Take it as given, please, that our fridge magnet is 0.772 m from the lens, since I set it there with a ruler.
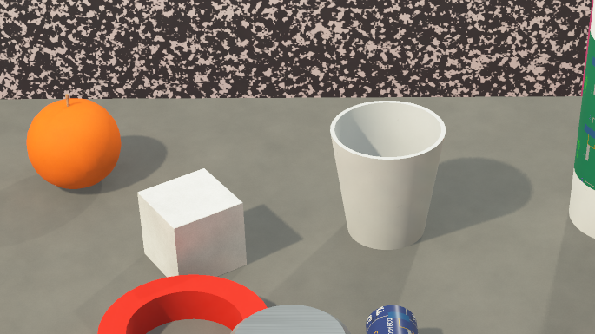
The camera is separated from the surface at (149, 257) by 0.9 m.
